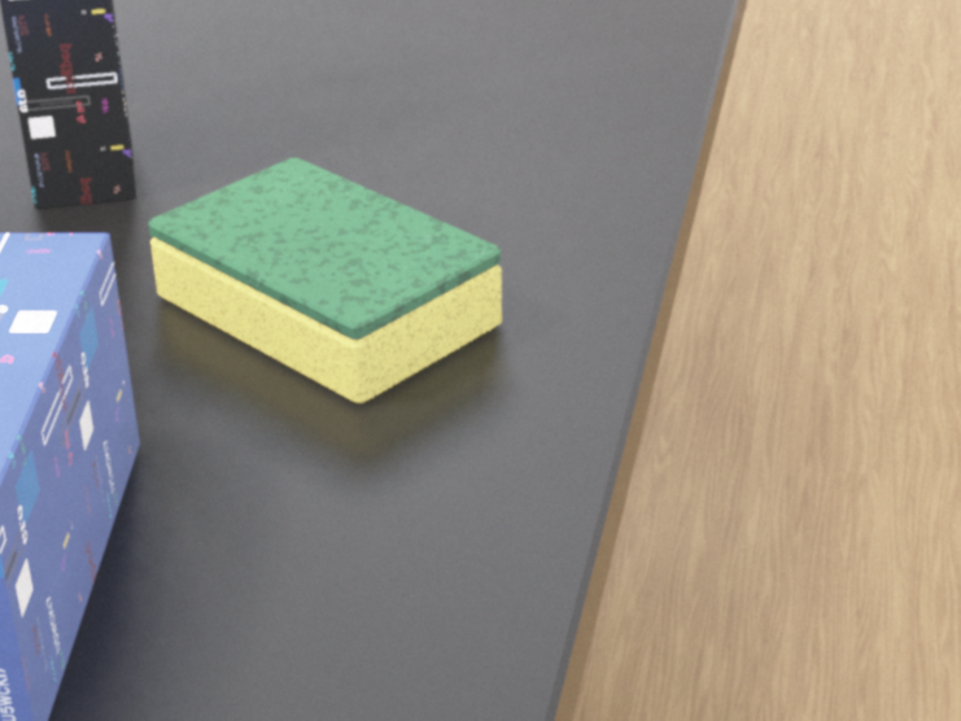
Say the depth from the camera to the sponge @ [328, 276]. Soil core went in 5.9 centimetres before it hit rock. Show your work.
True size ≈ 11.1 cm
Edge pixels: (171, 211), (467, 341)
Apparent size = √((467 - 171)² + (341 - 211)²) = 323 px
Focal length ≈ 1740 px
Depth = focal length × true size / apparent size = 1740 × 11.1 / 323 = 59.8 cm
